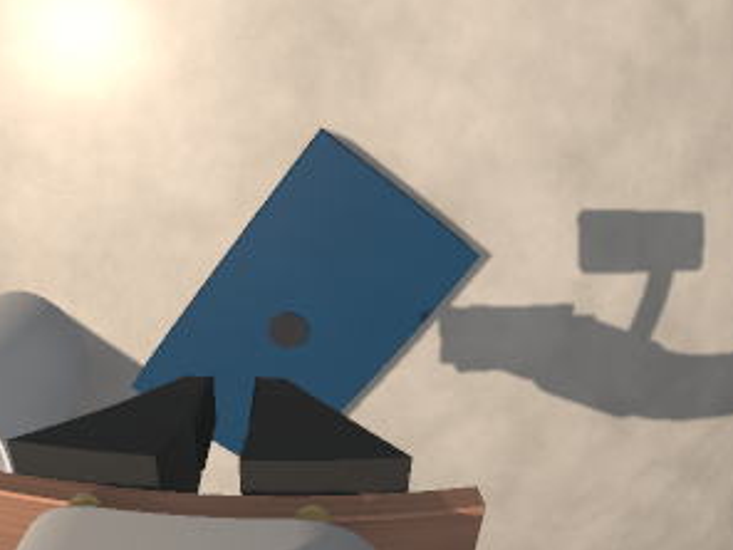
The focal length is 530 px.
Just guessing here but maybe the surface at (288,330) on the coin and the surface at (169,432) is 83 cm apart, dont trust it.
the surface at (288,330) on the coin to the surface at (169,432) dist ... 19 cm
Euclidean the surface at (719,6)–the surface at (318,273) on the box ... 32 cm
